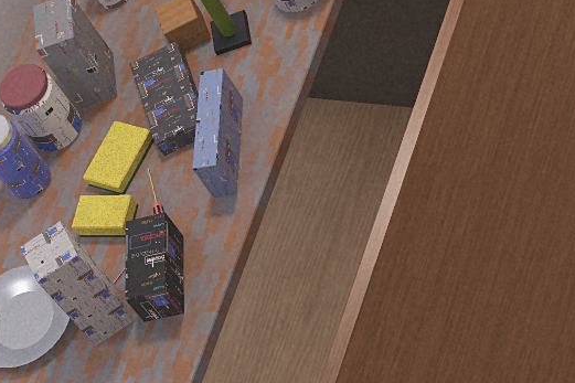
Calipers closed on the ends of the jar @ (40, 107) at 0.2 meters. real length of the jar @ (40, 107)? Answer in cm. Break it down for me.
Actual size ~ 20.0 cm, as given
So the length is 20.0 cm.
